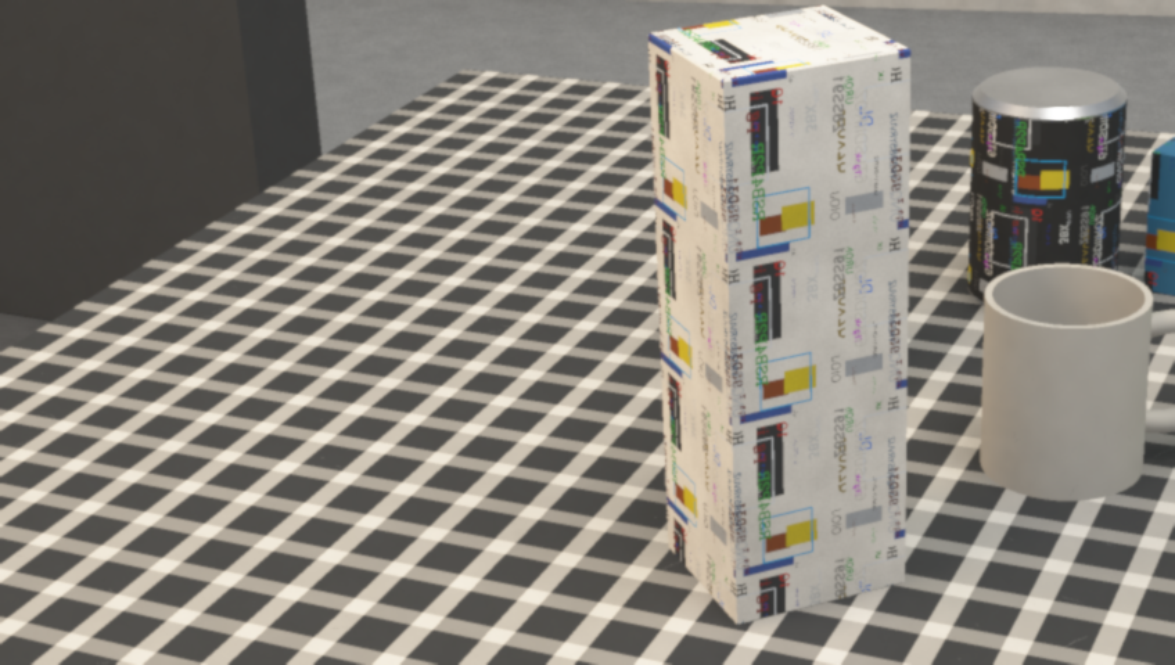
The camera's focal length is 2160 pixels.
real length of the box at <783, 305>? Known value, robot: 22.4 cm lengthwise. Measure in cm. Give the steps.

Actual size: about 22.4 cm (from the question)
So the length is 22.4 cm.
